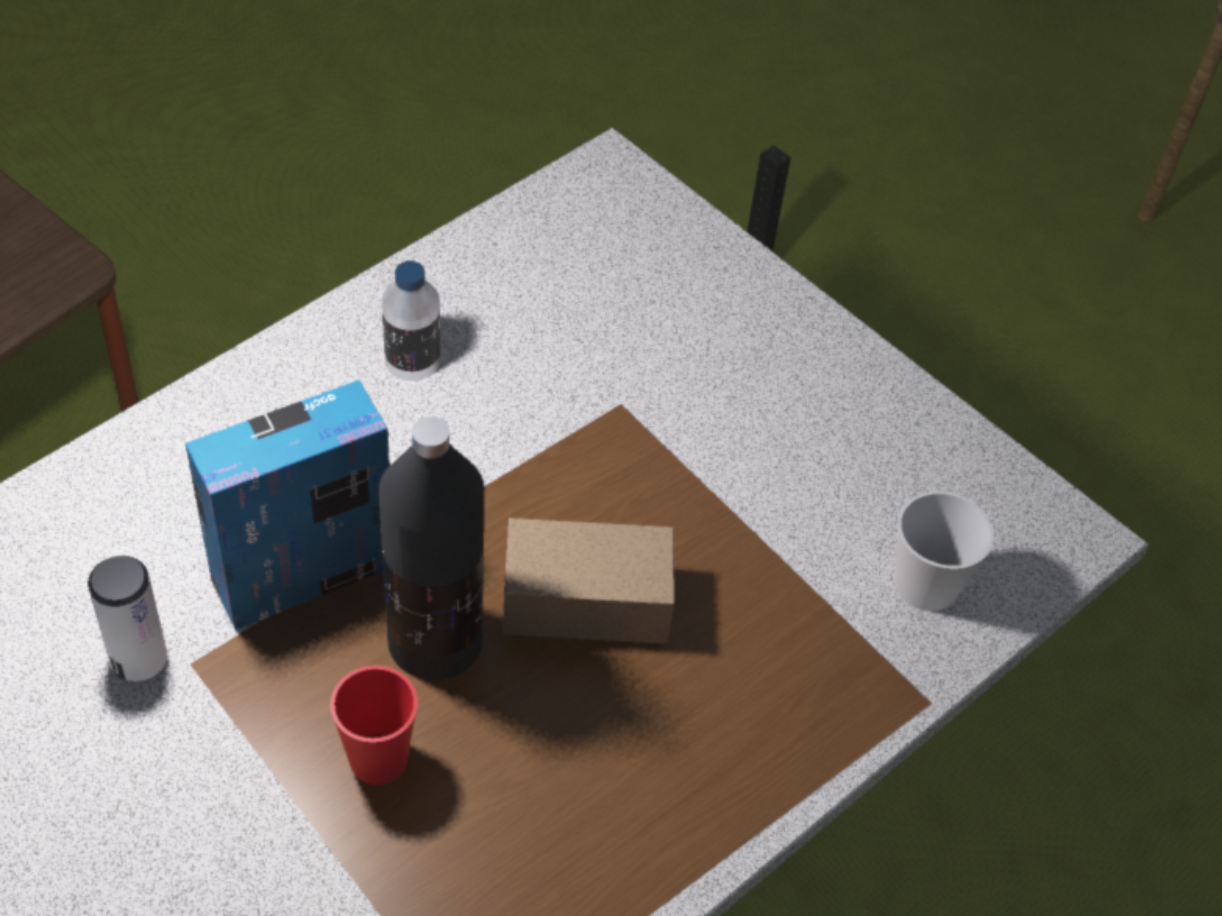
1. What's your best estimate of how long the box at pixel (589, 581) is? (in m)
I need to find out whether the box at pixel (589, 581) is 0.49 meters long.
Approximately 0.15 meters.
